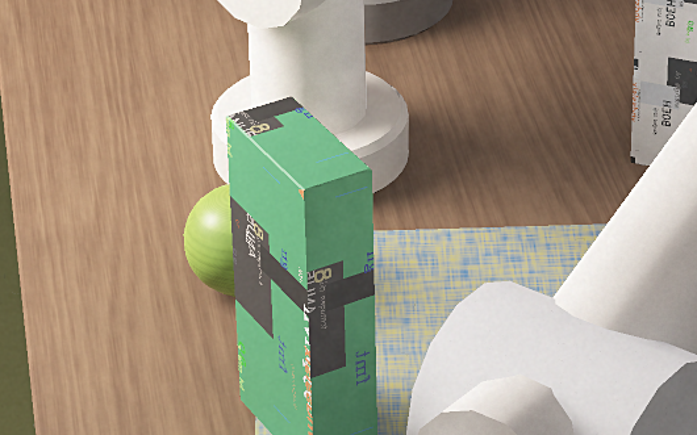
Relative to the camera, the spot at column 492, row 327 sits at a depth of 1.32 m.
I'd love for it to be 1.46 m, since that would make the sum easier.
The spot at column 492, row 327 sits 1.32 m from the camera.
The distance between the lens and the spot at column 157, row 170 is 1.74 m.
